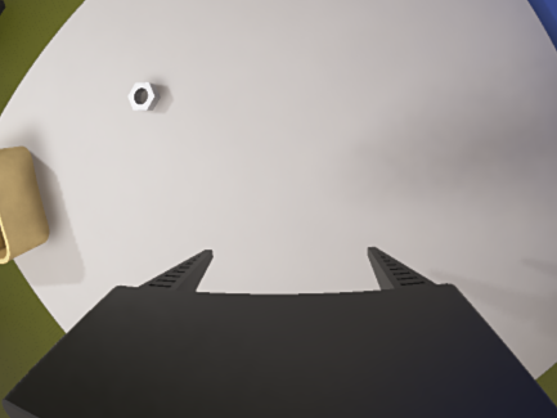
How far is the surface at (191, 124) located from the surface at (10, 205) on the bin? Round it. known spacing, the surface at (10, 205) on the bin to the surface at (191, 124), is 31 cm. 31 cm.
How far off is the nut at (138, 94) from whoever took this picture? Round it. 35 cm.
